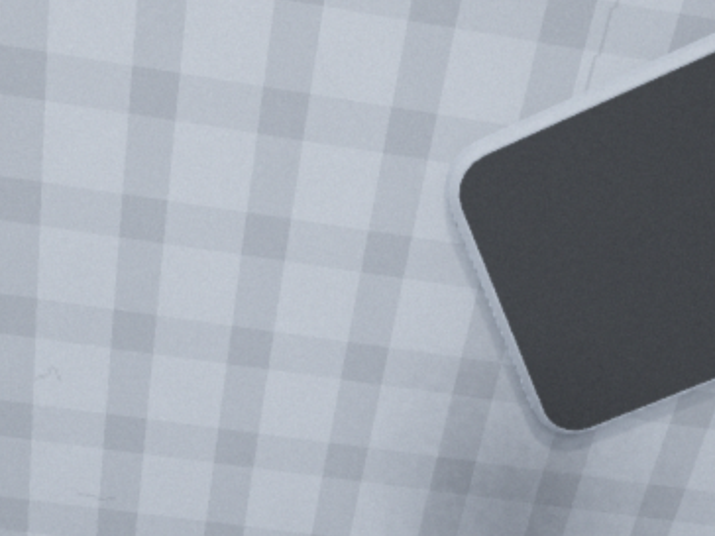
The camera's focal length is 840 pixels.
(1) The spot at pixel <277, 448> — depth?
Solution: About 212 millimeters
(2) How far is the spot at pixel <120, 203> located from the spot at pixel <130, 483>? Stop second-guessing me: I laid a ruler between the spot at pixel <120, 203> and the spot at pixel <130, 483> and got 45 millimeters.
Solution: 45 millimeters
